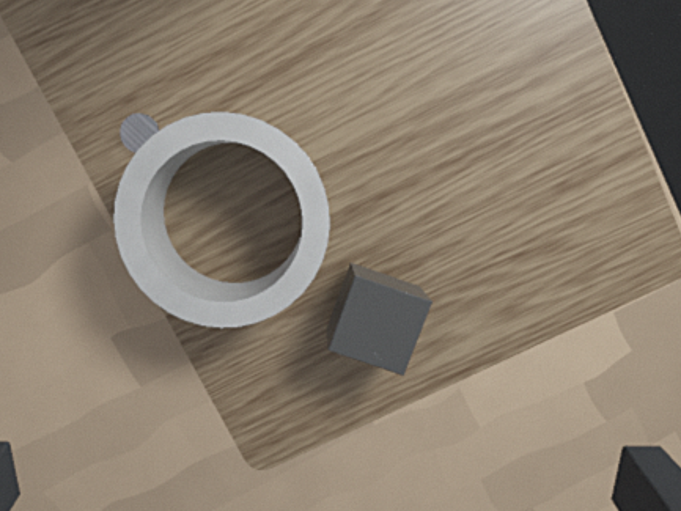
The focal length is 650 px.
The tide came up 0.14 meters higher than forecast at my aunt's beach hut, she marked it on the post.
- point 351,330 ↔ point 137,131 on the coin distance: 0.153 meters.
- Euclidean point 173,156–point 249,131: 0.038 meters.
